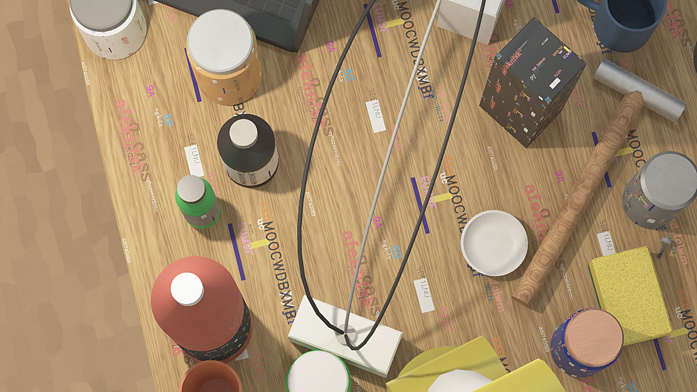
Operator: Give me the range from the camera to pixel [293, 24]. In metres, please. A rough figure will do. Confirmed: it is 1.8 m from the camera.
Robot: 1.8 m
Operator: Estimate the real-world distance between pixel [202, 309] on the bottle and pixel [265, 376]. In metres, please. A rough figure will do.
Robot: around 0.3 m
